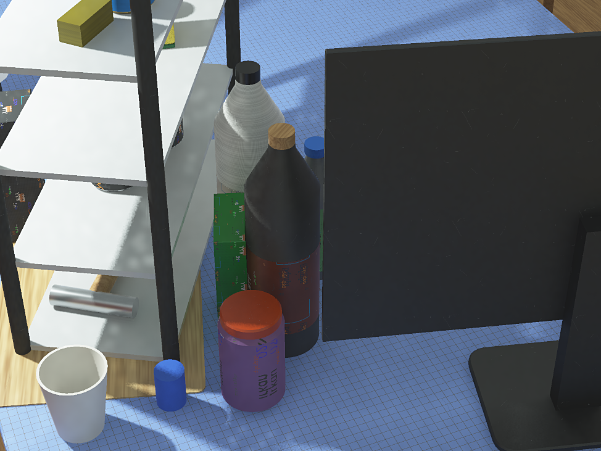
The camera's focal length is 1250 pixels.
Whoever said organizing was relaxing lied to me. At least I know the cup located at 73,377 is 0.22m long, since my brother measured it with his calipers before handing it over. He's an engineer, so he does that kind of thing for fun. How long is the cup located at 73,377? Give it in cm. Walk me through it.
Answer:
True size = 22.0 cm (as stated)
So the length is 22.0 cm.
